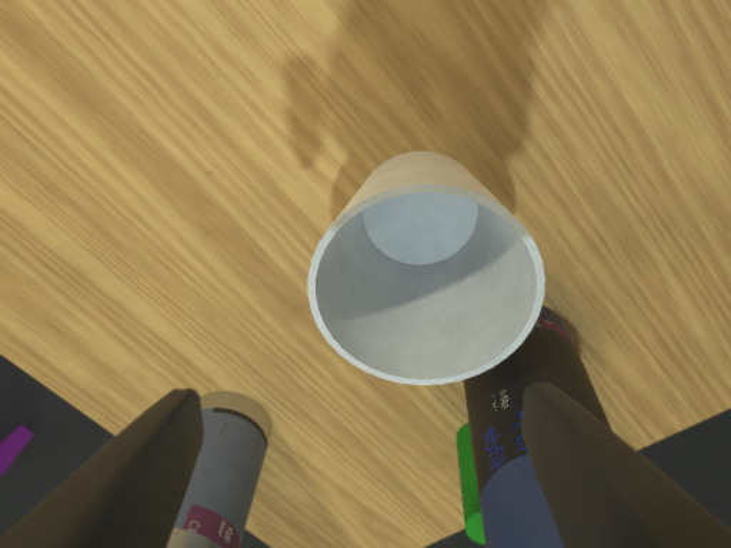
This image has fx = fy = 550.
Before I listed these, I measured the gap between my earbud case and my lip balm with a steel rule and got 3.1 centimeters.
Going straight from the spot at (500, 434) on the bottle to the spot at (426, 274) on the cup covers 8.8 centimeters.
